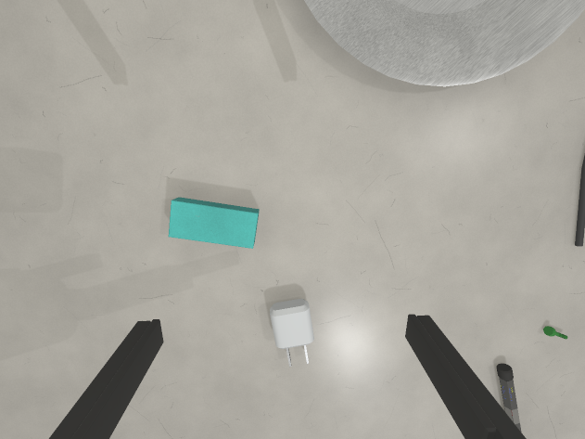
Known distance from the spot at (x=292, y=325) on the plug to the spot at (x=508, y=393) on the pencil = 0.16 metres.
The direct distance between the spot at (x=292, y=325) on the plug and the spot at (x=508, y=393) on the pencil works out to 0.16 metres.
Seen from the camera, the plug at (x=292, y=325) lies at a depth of 0.167 metres.
